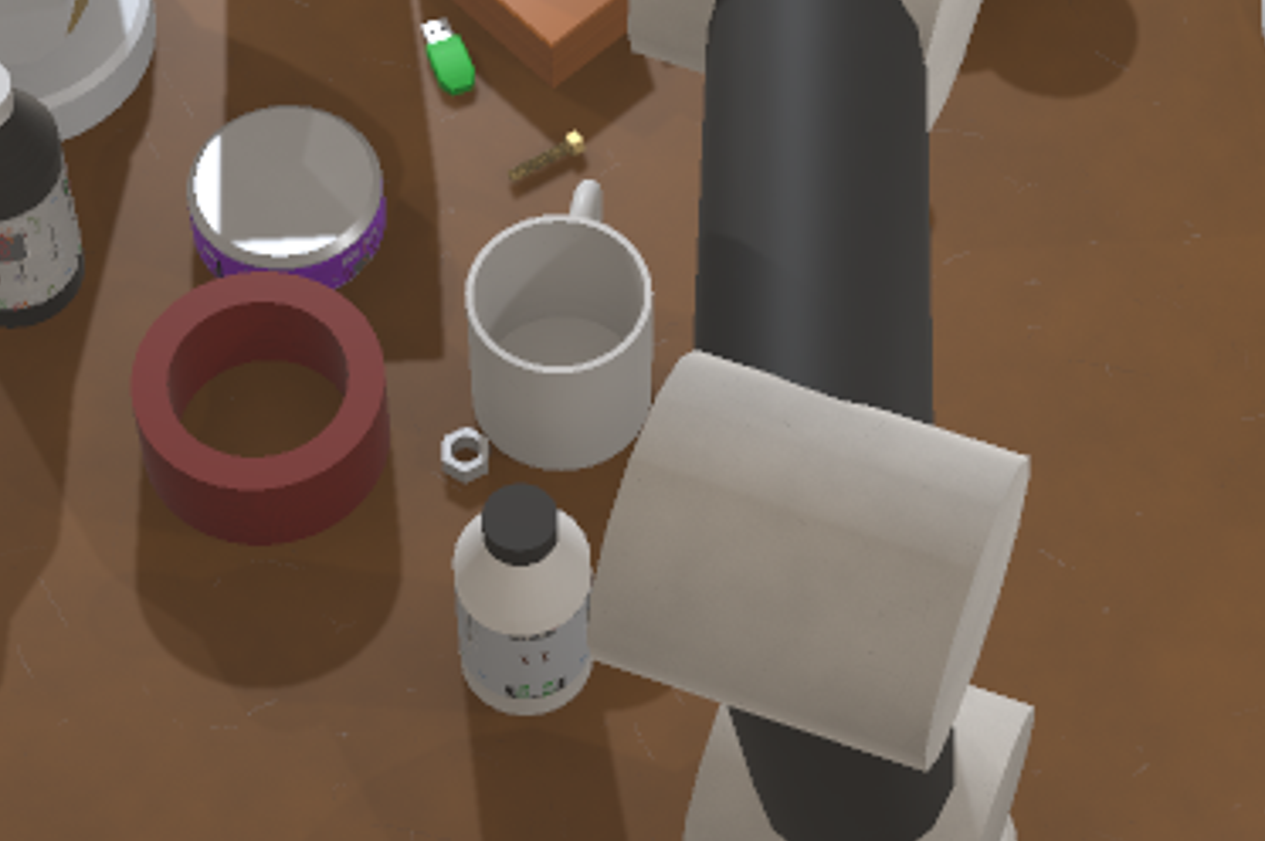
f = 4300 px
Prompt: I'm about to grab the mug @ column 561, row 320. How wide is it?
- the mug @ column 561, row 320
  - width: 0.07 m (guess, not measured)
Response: 0.08 m.

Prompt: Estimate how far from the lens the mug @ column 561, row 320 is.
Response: 1.87 m.

